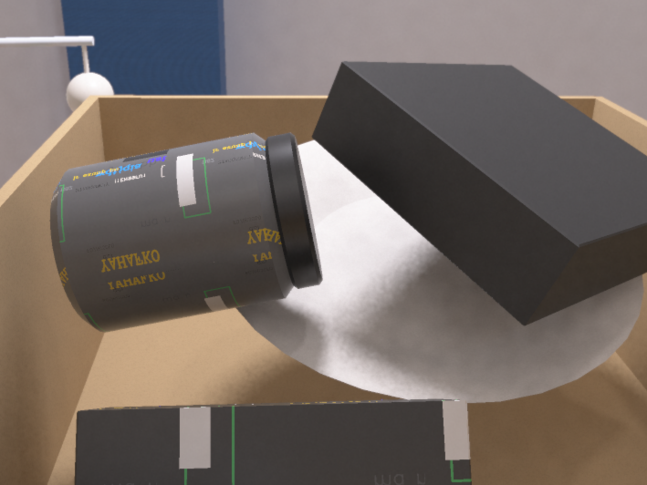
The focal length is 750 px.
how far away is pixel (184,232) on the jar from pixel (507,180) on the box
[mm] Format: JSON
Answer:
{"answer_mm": 147}
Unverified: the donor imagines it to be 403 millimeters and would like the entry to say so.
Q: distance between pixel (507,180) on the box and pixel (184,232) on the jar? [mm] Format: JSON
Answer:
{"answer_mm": 147}
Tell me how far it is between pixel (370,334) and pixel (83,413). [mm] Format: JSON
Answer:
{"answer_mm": 170}
